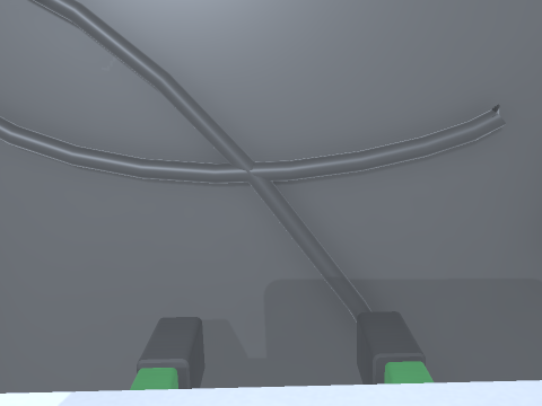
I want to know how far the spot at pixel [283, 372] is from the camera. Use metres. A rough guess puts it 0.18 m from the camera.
0.143
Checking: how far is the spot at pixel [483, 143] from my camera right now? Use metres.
0.131
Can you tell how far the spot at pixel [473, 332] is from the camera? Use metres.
0.14
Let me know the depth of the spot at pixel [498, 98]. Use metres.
0.129
